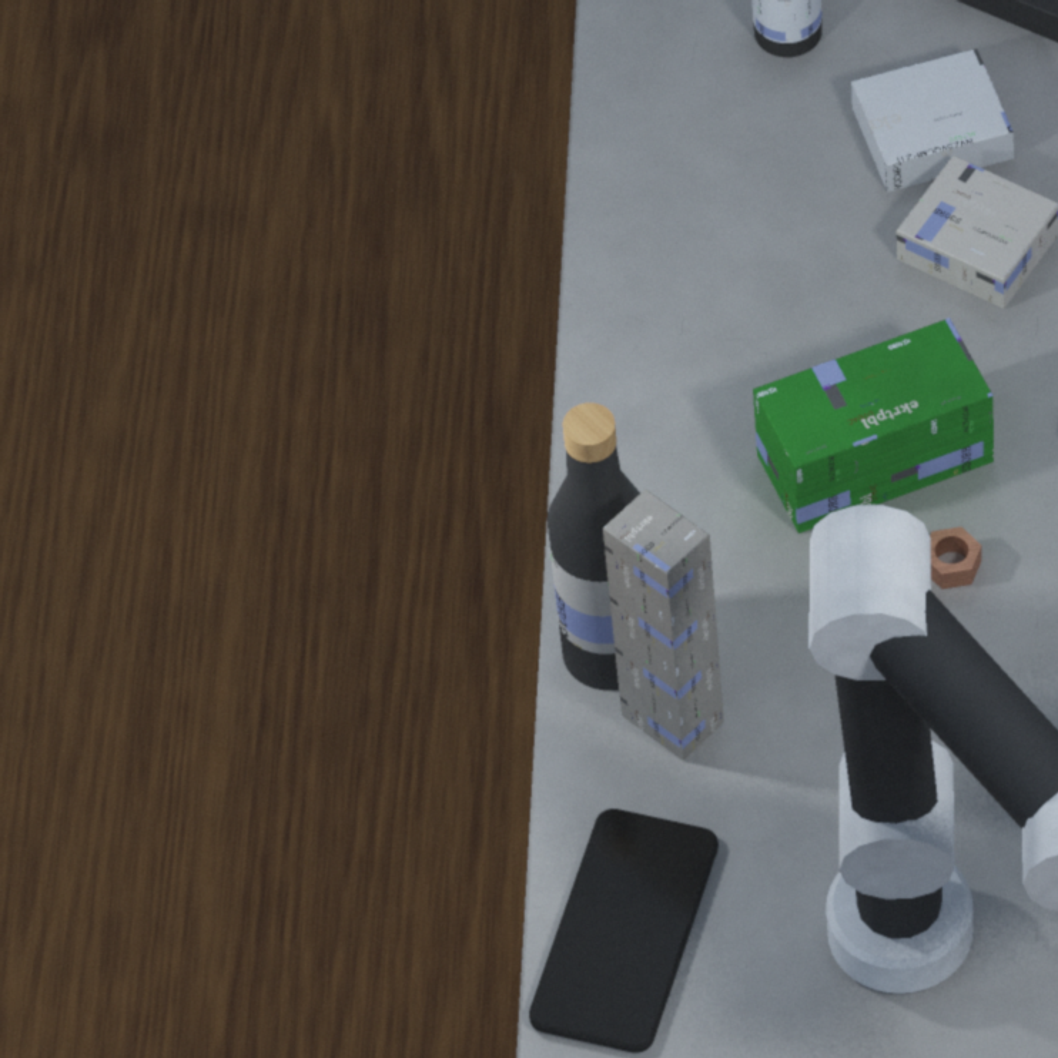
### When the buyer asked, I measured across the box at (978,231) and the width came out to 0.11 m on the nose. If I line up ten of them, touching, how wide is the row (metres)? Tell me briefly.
Going by the figure you gave, it's 1.1 m.

